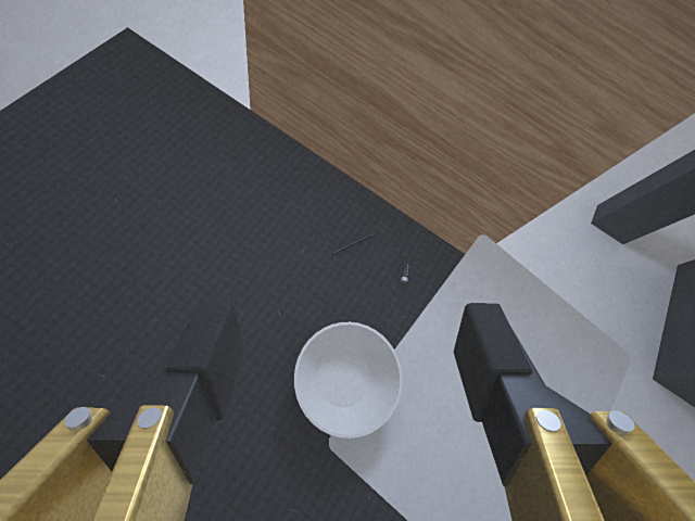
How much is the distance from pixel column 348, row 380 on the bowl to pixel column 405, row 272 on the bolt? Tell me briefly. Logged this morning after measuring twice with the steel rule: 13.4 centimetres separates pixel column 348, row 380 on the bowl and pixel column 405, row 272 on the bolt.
It comes to 13.4 centimetres.
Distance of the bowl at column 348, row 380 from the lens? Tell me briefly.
It's 35.9 centimetres away.
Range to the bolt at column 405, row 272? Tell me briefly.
41 centimetres.
